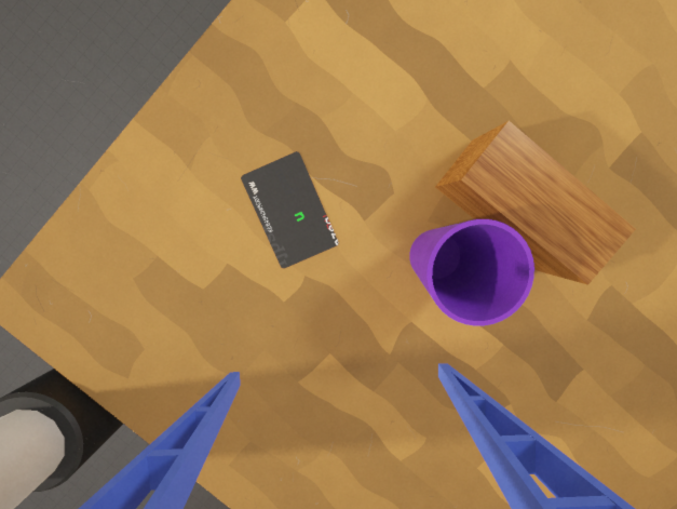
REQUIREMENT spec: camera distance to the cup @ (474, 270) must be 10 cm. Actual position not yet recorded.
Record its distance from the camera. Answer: roughly 28.7 cm
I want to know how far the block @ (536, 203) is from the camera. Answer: roughly 25.2 cm
